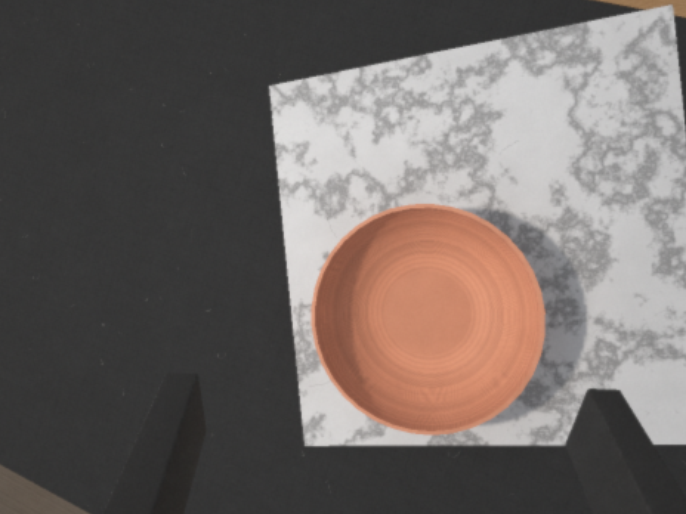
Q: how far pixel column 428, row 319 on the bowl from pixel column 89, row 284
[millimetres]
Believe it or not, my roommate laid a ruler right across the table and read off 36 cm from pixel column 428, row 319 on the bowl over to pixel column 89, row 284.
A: 360mm
